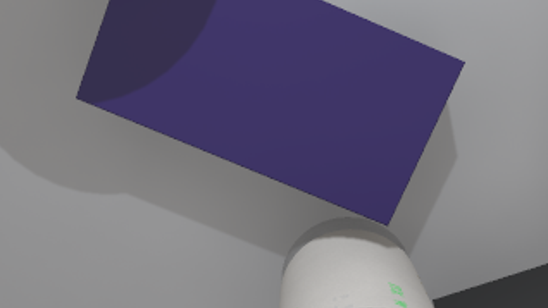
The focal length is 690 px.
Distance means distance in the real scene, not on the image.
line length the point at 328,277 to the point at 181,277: 7.7 centimetres
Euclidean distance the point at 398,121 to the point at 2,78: 13.4 centimetres
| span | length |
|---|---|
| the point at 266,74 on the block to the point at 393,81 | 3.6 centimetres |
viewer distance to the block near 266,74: 19.5 centimetres
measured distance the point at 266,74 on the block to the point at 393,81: 3.6 centimetres
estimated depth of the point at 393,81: 19.4 centimetres
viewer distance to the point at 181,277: 24.6 centimetres
